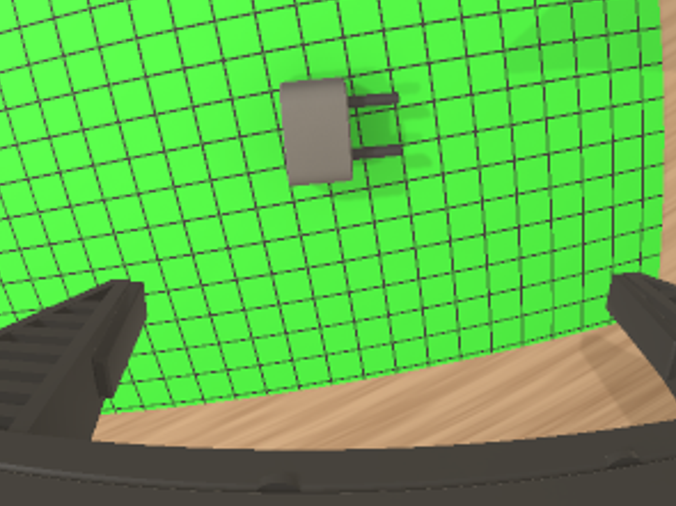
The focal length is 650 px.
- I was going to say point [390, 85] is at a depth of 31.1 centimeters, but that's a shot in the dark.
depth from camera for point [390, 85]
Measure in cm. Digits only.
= 22.9
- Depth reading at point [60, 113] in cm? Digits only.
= 22.4
